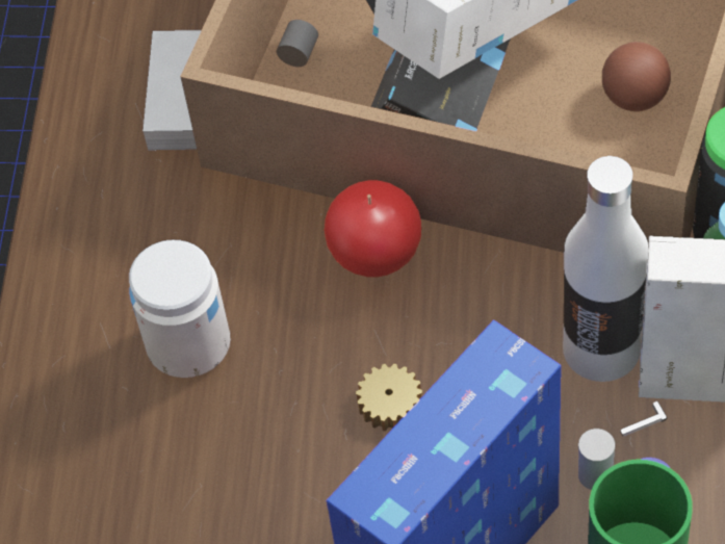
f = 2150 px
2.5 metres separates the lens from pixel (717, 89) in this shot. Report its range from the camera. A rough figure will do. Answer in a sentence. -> It's 2.5 metres, as stated.
